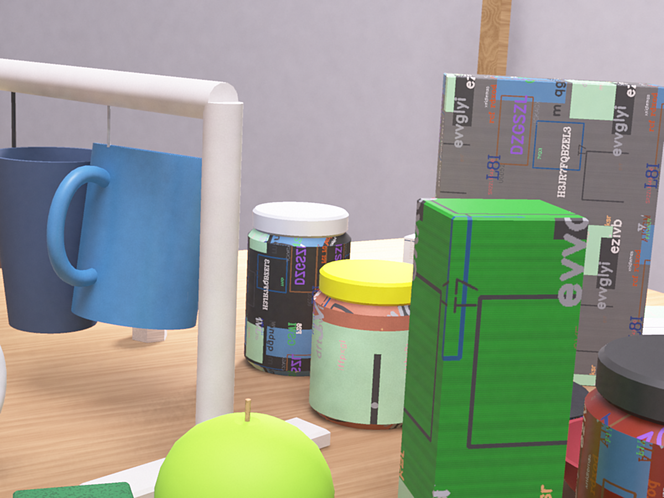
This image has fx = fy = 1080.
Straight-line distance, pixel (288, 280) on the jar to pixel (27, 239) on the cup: 18.8 cm.
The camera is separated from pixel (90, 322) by 71.3 cm.
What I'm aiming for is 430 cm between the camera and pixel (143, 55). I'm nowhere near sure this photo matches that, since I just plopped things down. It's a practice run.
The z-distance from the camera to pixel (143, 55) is 427.8 cm.
